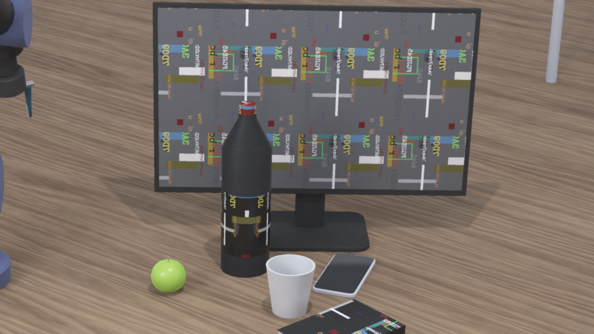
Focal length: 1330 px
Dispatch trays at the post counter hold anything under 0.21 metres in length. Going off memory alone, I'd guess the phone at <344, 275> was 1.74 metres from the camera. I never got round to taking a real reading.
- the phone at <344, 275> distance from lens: 2.37 metres
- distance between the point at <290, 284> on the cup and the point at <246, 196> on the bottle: 0.2 metres
